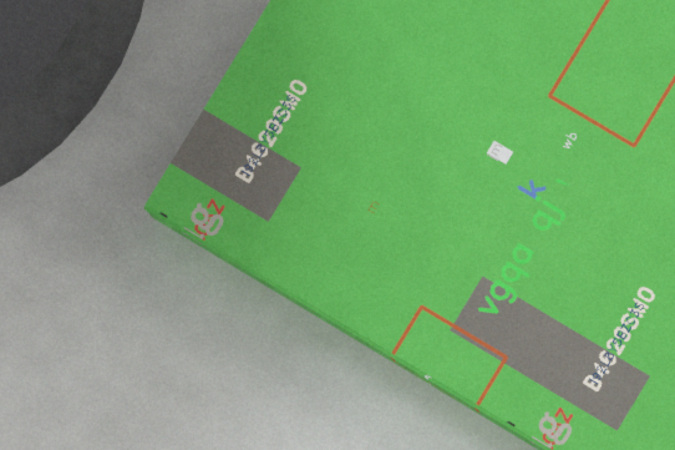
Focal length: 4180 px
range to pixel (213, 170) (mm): 1168
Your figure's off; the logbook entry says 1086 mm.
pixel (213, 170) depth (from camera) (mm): 1086
